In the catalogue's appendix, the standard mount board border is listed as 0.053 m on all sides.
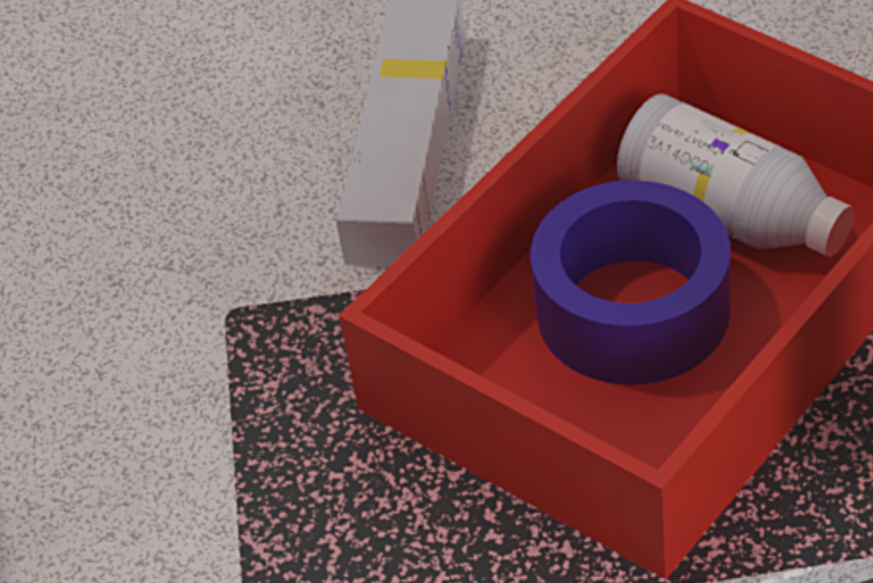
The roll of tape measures 0.1 m across.
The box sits 1.24 m from the camera.
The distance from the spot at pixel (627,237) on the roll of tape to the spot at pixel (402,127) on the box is 0.15 m.
